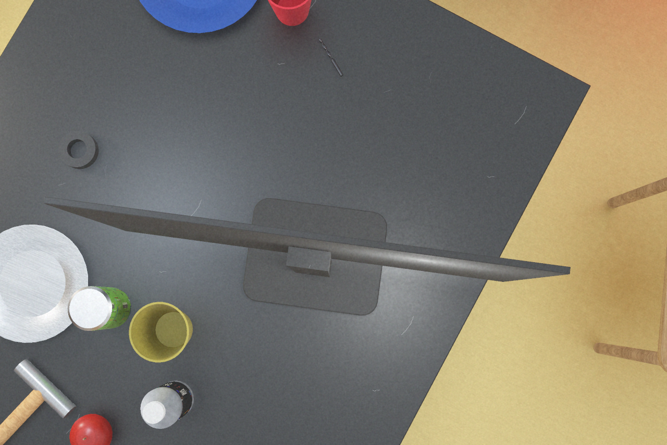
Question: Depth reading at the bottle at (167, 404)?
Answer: Approximately 118.6 cm.

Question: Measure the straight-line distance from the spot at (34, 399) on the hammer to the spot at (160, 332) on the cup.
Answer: Approximately 21.9 cm.

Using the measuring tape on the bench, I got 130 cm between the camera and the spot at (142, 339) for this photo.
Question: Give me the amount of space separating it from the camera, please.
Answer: 130 cm.

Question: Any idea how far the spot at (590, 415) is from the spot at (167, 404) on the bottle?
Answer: Approximately 134.9 cm.

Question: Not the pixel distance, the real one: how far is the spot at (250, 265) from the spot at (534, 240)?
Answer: Approximately 108.4 cm.

